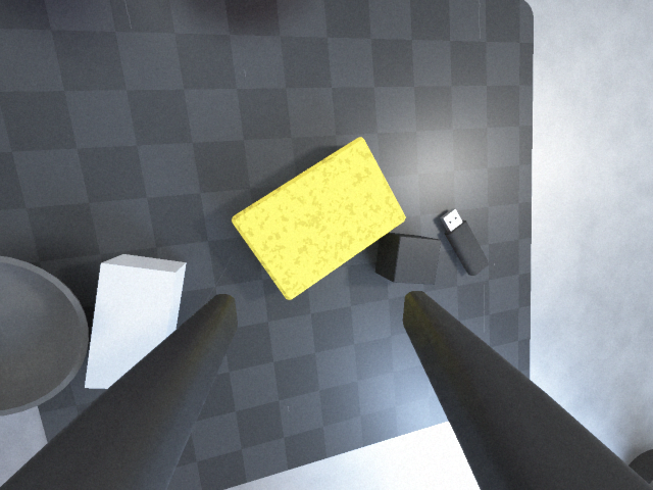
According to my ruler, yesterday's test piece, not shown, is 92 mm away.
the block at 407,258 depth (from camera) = 190 mm
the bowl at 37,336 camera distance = 168 mm
